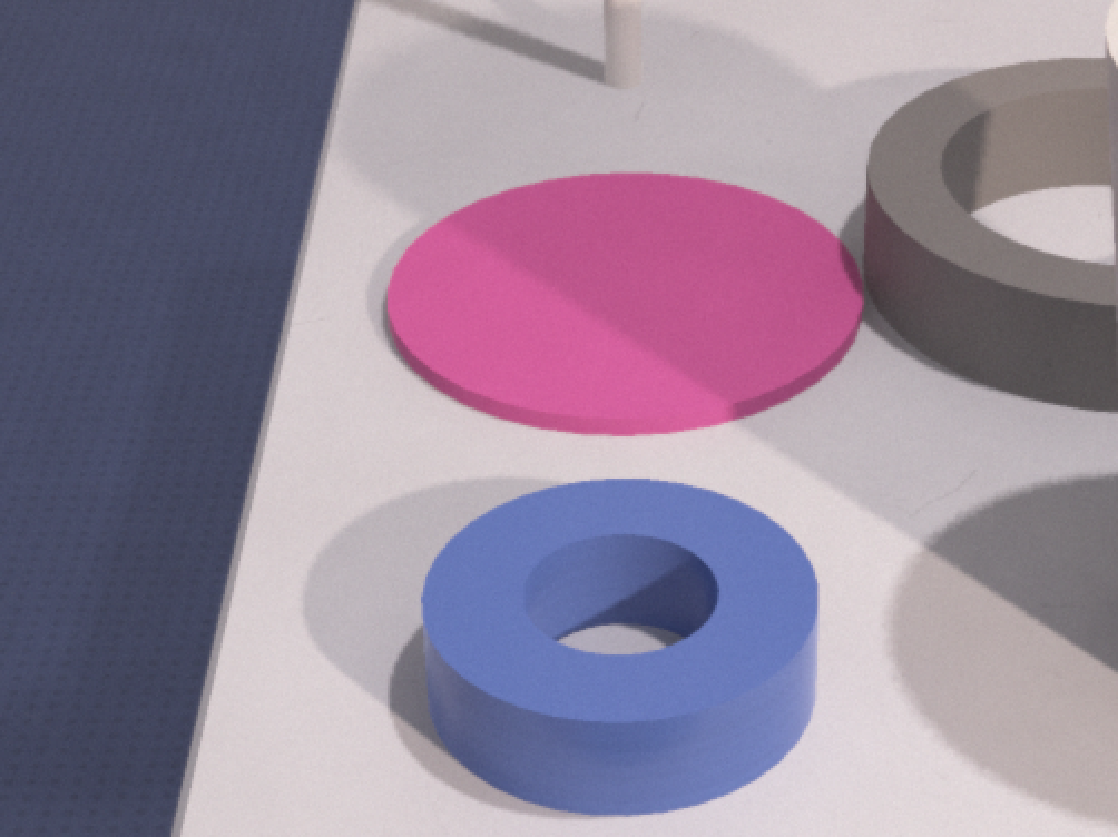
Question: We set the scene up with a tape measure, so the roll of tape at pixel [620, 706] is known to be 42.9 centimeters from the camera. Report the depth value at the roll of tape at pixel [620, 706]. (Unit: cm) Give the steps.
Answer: Distance = 42.9 cm, as given
There's nothing to calculate: the depth is 42.9 cm.
